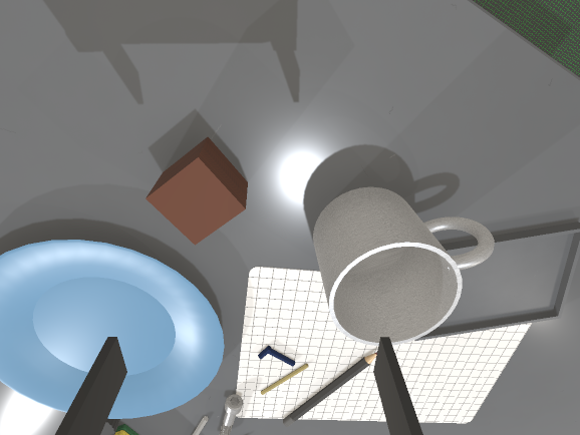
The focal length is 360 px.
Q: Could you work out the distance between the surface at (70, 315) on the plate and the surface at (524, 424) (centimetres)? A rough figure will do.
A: About 55 cm.
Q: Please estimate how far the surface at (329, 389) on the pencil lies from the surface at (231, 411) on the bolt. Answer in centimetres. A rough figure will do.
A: About 11 cm.
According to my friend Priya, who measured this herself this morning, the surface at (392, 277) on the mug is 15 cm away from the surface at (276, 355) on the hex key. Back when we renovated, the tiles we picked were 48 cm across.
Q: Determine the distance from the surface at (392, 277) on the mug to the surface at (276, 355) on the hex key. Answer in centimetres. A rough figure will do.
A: 15 cm.
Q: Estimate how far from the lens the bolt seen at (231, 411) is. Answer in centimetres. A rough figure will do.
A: About 39 cm.
